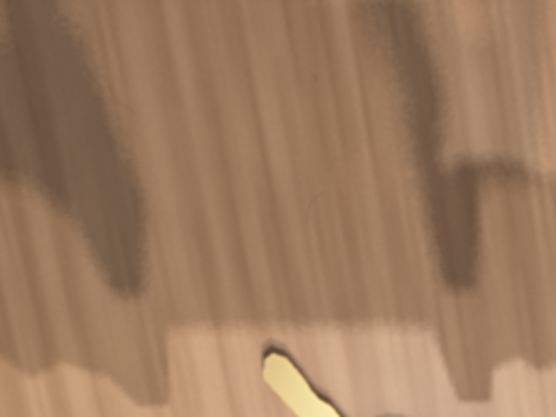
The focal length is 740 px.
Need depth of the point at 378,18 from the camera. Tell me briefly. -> It's about 0.159m away.
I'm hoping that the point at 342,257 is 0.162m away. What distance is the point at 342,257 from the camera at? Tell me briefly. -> The point at 342,257 sits about 0.165m away.
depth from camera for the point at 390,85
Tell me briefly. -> Estimated at 0.16m.
